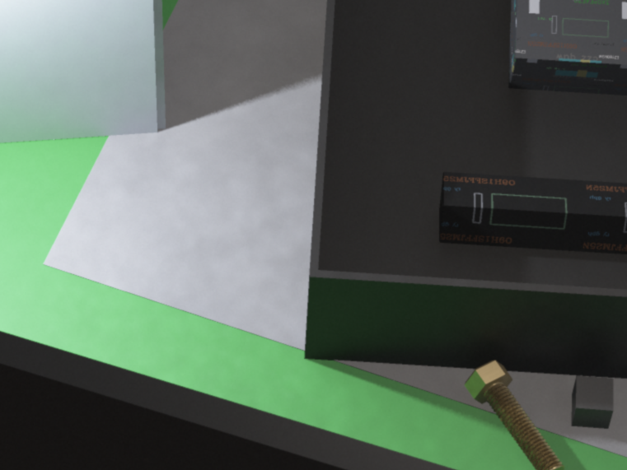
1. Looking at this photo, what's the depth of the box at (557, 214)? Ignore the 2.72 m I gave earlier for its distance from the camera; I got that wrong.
1.96 m.
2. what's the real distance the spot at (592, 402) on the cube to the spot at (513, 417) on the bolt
0.06 m.
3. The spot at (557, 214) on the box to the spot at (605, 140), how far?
0.13 m.
